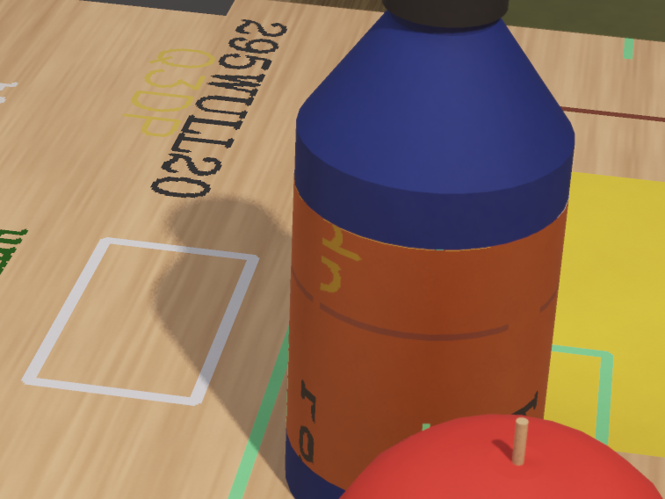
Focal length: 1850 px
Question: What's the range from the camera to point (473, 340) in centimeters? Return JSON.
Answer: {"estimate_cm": 44.3}

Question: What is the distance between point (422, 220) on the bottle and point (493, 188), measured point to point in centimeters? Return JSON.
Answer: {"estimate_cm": 1.8}

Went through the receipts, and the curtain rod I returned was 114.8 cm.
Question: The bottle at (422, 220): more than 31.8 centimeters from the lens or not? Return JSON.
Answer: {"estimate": true}

